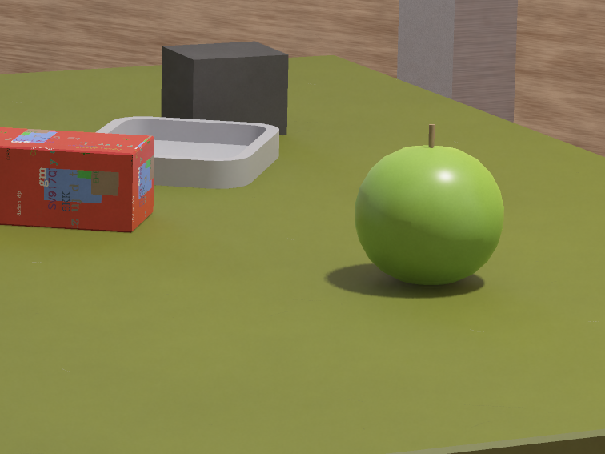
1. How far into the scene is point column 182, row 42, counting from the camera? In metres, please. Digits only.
4.55
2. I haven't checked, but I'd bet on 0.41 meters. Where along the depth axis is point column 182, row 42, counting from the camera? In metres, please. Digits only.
4.55
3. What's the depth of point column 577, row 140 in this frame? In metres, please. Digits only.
4.26
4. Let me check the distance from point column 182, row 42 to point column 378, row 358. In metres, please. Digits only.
3.19
